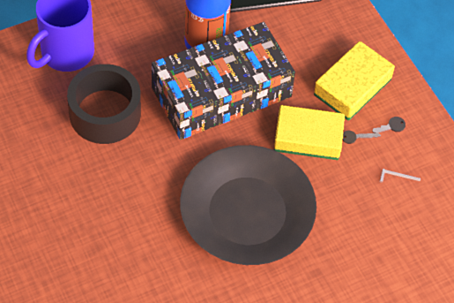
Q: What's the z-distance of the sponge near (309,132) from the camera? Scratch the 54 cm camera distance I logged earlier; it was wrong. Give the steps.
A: True span ~ 8.5 cm
Edges: (277, 128), (341, 137)
Span in pixels = sqrt((341 - 277)**2 + (137 - 128)**2) = 65 px
Focal length ~ 1290 px
Distance from the camera = focal length * true span / span in pixels = 1290 * 8.5 / 65 = 168.7 cm
